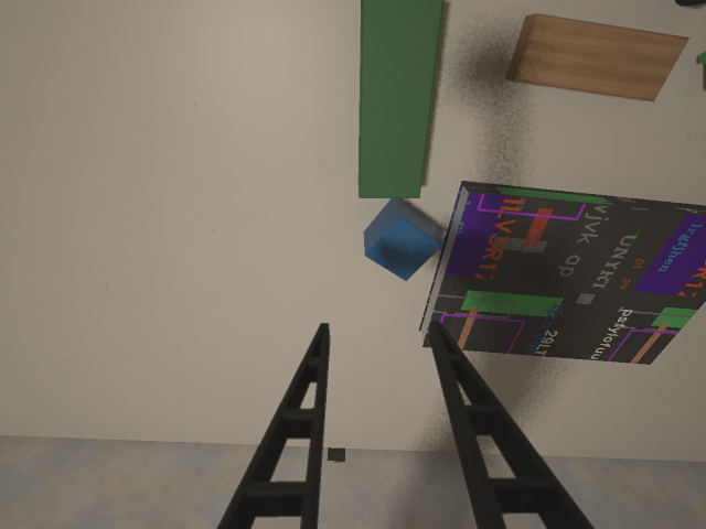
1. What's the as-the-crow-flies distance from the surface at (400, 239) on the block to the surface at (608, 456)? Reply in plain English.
Roughly 534 mm in a straight line.
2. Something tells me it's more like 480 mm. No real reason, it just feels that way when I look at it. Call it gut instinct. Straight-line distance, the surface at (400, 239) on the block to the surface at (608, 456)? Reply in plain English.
My estimate is 534 mm.
